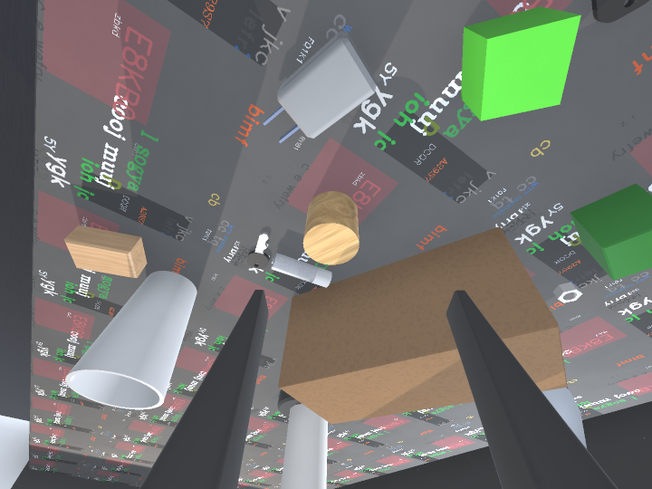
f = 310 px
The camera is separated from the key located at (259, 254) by 26 cm.
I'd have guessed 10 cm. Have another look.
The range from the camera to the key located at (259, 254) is 26 cm.
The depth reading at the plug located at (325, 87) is 15 cm.
